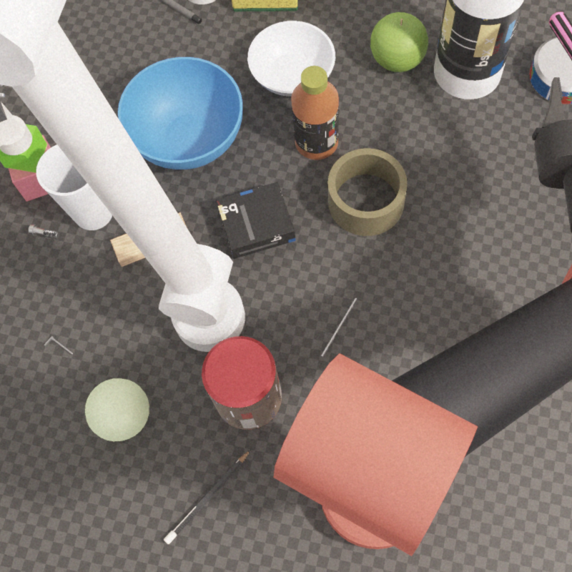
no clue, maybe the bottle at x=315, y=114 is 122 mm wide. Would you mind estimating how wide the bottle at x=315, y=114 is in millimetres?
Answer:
about 52 mm
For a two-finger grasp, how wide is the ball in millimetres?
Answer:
about 65 mm
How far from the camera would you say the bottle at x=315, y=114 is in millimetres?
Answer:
about 962 mm
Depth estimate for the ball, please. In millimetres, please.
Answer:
about 867 mm
